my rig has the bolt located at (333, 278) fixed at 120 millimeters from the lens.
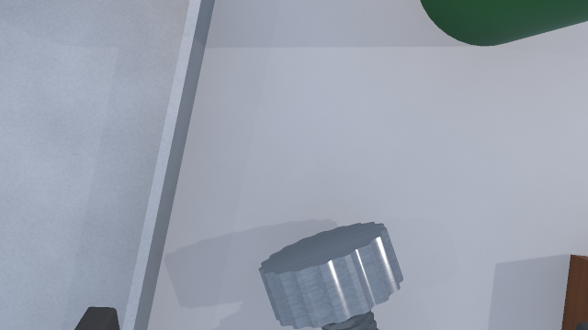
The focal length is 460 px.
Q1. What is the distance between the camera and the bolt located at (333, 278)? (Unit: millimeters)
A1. According to the information above, 120 millimeters.

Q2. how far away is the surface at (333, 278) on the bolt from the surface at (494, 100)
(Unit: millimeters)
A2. It comes to 90 millimeters.

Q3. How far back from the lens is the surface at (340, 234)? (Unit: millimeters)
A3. That's 146 millimeters.

